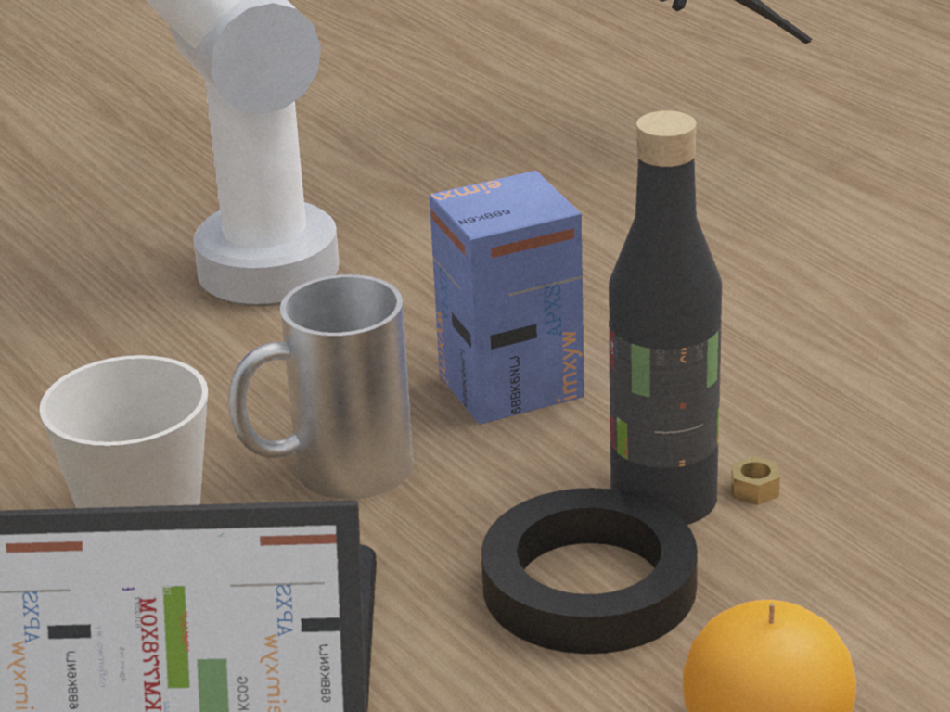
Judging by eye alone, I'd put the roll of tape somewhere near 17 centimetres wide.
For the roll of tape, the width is 11.1 centimetres.
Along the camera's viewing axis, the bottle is 110.4 centimetres out.
